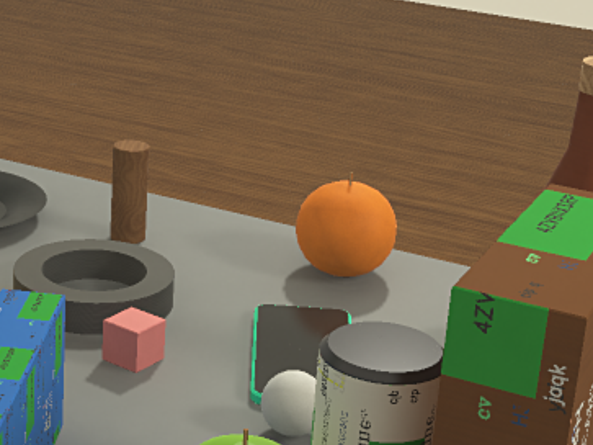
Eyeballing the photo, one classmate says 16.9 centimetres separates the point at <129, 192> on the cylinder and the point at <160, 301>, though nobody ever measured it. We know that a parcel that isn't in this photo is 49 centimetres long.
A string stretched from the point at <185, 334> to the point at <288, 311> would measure 7.8 centimetres.
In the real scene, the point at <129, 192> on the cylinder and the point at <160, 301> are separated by 14.5 centimetres, point to point.
